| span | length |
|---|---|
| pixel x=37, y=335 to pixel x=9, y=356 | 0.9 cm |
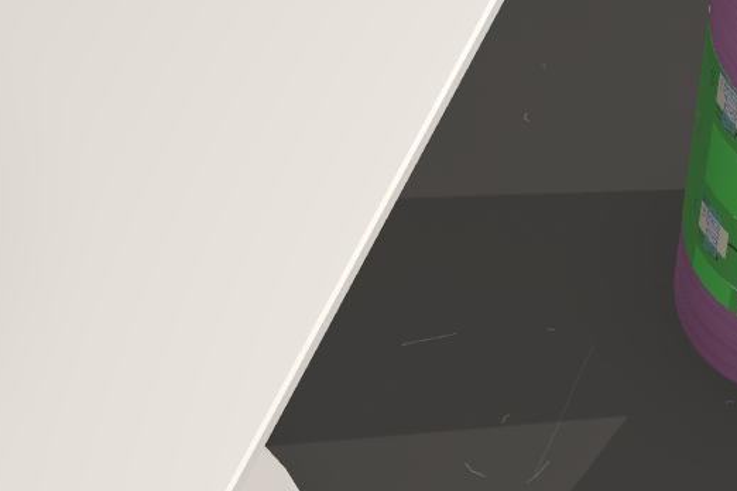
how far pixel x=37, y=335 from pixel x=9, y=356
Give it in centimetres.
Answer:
0.9 cm
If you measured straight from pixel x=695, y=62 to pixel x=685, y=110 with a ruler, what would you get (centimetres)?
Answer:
2.2 cm
